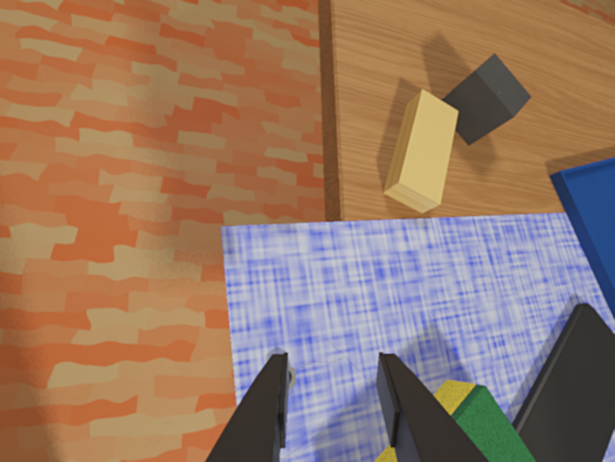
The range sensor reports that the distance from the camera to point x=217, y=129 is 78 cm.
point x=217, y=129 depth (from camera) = 78 cm
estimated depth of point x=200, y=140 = 76 cm
